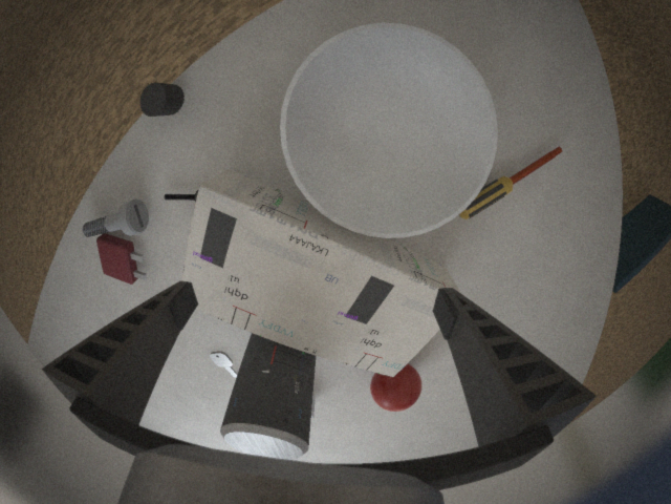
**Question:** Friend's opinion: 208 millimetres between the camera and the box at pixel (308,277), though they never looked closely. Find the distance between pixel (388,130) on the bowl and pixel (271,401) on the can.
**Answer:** 199 millimetres

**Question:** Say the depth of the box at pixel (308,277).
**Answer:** 165 millimetres

